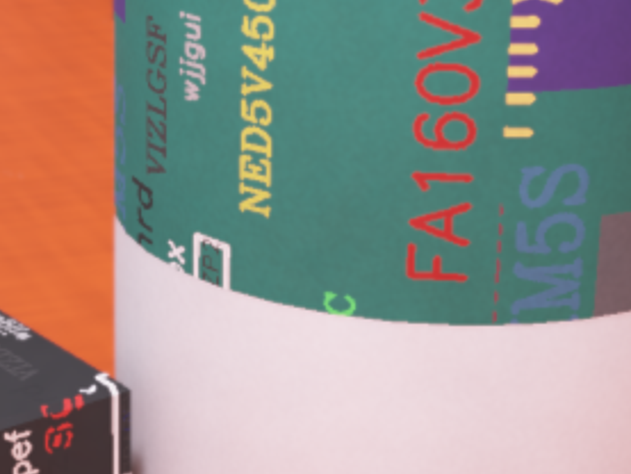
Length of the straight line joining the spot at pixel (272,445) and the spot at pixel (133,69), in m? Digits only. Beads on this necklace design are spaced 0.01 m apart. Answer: 0.044
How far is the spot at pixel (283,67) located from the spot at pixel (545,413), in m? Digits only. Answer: 0.046
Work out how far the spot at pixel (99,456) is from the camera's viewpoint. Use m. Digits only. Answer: 0.211
